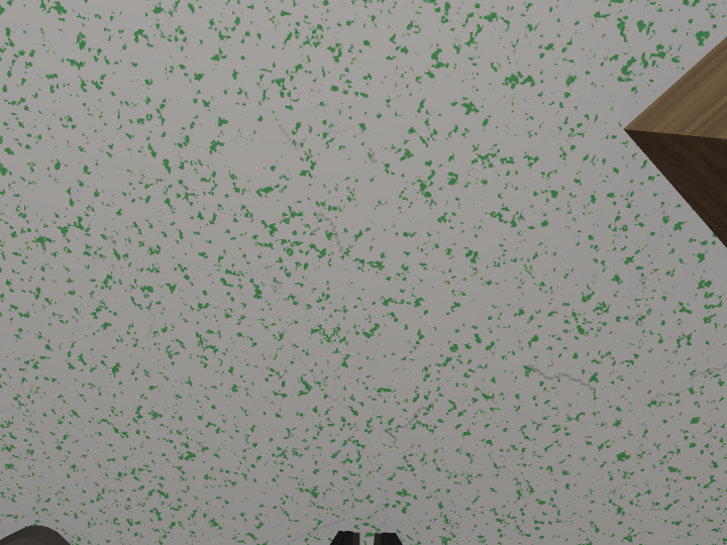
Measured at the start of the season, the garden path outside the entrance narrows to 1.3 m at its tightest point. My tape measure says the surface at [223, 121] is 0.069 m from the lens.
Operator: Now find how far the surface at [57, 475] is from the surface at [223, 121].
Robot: I get 0.074 m.
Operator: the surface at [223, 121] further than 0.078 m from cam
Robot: nope
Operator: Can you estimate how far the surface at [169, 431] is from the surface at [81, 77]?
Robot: I get 0.059 m.
